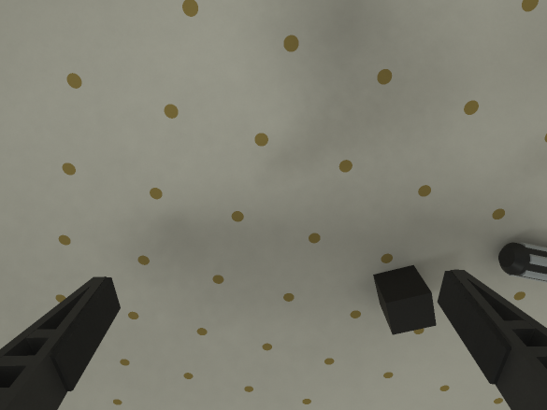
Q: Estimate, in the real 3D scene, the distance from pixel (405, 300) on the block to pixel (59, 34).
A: ~7 in.
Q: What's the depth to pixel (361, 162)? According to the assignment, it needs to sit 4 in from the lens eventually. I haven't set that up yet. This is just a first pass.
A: ~6 in.
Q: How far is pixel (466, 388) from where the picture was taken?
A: ~8 in.
